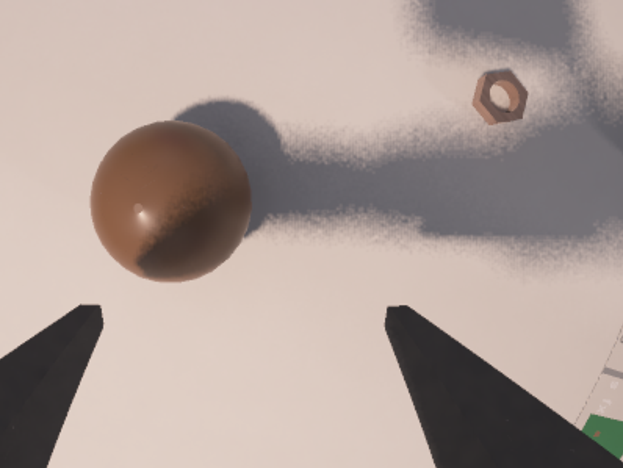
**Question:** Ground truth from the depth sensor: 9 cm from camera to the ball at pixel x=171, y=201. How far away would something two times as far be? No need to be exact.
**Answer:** 18 cm

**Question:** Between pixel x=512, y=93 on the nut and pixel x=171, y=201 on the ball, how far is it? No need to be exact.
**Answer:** 10 cm

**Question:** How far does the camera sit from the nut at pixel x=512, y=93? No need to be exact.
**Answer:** 12 cm

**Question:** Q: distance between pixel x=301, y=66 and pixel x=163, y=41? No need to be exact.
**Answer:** 4 cm

